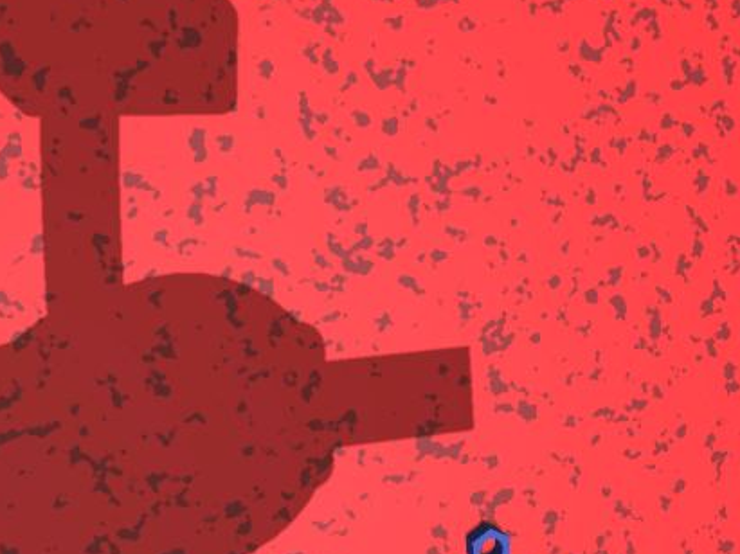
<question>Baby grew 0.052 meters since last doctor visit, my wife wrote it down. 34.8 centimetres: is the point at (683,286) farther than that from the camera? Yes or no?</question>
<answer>no</answer>
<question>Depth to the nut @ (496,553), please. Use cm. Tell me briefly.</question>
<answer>The nut @ (496,553) sits about 20.5 centimetres away.</answer>
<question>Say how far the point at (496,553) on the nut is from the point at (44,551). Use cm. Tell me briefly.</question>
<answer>roughly 10.8 centimetres</answer>
